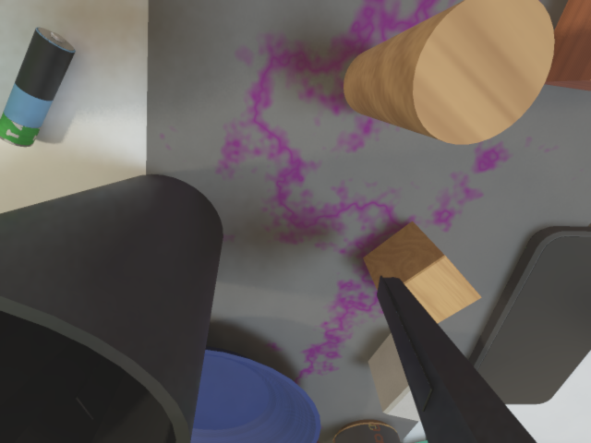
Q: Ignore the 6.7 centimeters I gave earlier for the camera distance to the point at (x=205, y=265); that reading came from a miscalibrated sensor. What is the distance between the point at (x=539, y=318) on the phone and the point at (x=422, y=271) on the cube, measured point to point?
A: Around 10.4 centimeters.
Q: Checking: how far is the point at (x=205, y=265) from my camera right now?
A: Somewhere near 8.6 centimeters.
